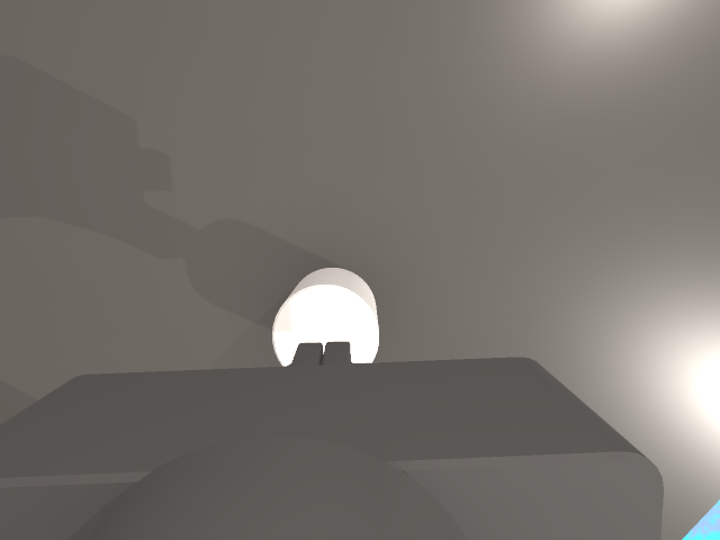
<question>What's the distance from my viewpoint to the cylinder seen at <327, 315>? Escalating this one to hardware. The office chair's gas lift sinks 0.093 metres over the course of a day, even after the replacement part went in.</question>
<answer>0.171 metres.</answer>
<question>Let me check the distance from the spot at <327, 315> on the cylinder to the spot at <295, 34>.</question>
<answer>0.117 metres</answer>
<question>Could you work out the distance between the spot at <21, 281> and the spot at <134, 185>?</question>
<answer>That's roughly 0.069 metres.</answer>
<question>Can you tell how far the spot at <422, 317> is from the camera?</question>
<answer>Depth: 0.215 metres.</answer>
